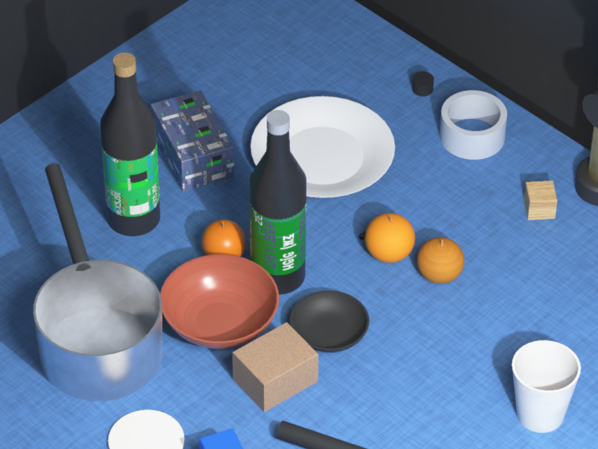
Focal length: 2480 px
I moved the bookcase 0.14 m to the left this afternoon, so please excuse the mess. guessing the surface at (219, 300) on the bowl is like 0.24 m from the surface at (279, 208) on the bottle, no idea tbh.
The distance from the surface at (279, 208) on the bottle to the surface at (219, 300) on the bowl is 0.19 m.
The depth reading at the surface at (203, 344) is 3.3 m.
